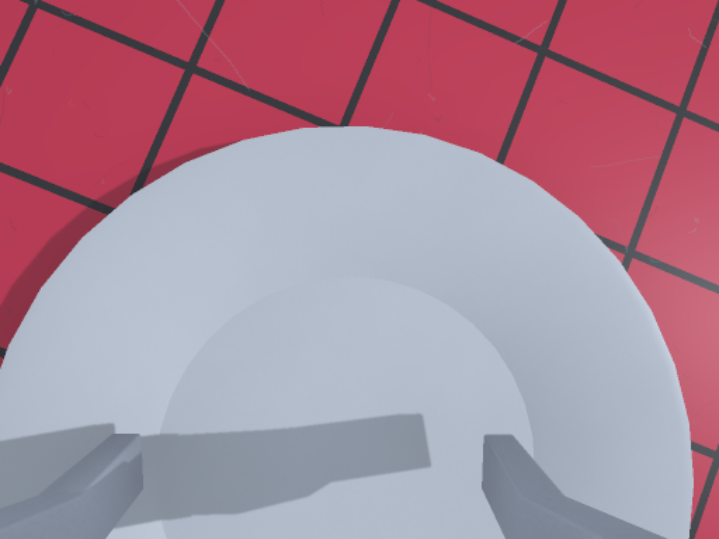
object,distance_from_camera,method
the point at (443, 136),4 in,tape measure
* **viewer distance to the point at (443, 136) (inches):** 4
